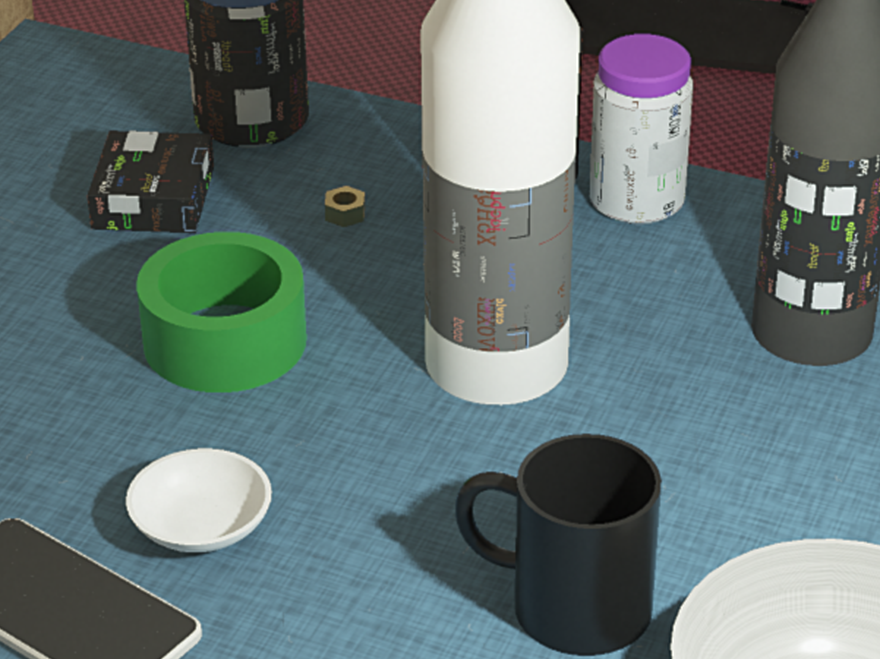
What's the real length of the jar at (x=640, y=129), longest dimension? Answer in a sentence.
My estimate is 0.12 m.
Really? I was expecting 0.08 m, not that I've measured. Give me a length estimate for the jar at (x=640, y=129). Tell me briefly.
0.12 m.
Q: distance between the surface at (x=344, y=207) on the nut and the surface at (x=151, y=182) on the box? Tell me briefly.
About 0.13 m apart.
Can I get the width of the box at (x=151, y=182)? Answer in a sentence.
That'd be about 0.08 m.
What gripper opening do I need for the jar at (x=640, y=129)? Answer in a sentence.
I'd say 0.06 m.
